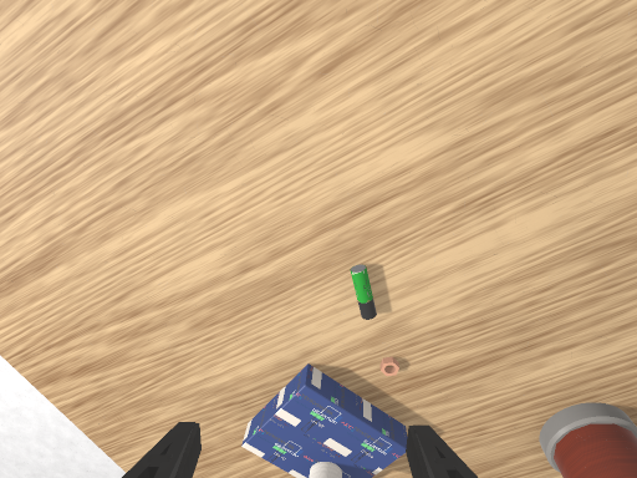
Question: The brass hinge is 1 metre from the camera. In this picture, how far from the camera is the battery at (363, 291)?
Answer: Close to 0.354 metres.

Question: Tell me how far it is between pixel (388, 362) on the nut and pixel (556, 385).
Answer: roughly 0.168 metres

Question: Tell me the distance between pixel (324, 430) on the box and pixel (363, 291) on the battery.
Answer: Somewhere around 0.157 metres.

